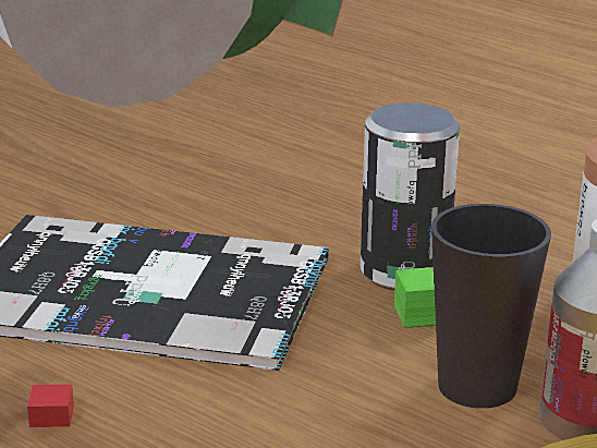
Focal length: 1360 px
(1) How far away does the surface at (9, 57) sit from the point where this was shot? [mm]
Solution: 1419 mm
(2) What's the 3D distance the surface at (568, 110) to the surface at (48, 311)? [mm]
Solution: 594 mm
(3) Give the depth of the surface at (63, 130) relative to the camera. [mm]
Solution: 1245 mm
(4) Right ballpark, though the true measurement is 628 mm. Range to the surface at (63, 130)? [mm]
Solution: 628 mm
